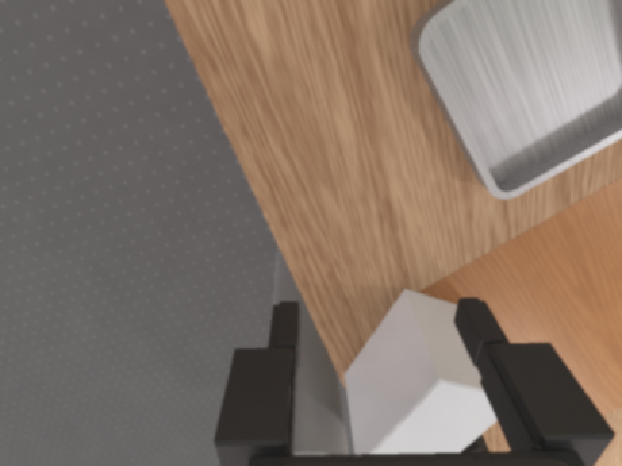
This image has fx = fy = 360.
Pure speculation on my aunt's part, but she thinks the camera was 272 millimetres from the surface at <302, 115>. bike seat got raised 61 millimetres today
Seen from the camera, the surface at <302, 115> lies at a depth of 191 millimetres.
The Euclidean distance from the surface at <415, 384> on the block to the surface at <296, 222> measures 121 millimetres.
